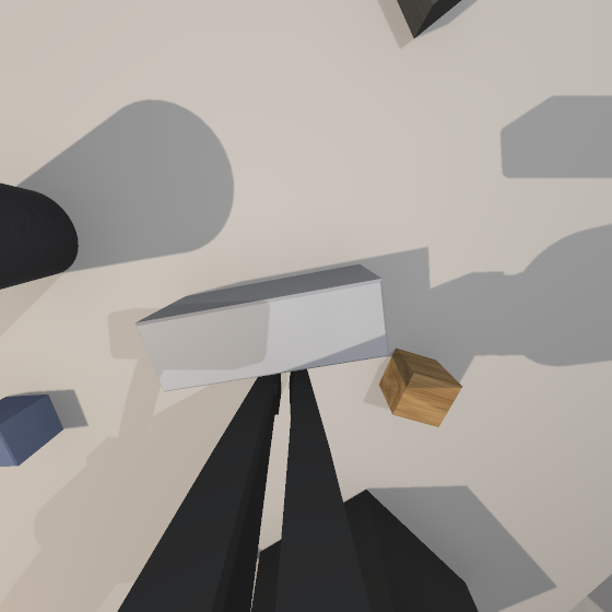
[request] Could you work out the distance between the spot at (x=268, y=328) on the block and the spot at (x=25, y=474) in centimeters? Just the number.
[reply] 26
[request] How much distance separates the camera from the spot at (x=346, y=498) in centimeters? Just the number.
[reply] 20.1
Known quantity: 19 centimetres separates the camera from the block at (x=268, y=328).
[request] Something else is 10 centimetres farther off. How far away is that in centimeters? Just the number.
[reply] 29
